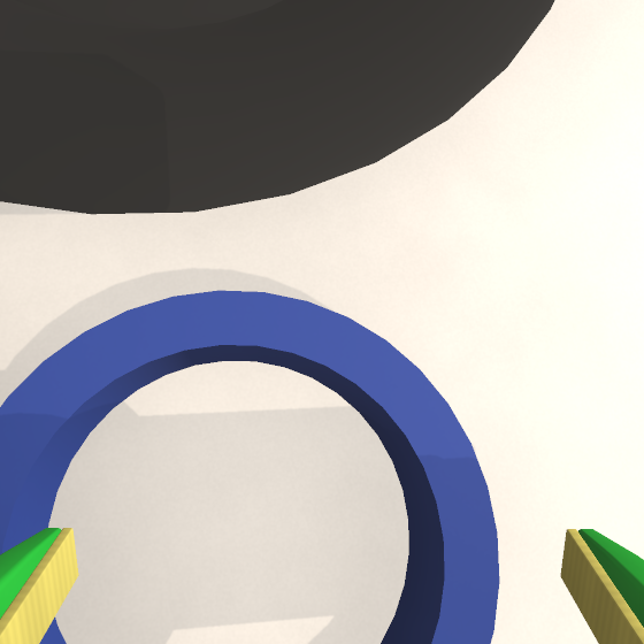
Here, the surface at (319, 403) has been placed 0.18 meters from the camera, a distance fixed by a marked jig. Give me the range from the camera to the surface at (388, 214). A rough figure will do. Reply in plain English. Along the camera's viewing axis, the surface at (388, 214) is 0.19 meters out.
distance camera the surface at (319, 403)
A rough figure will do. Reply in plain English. The surface at (319, 403) has a depth from the camera of 0.18 meters.
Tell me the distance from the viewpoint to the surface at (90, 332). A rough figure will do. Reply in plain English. The camera is separated from the surface at (90, 332) by 0.14 meters.
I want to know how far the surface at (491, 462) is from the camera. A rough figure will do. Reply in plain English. The camera is separated from the surface at (491, 462) by 0.18 meters.
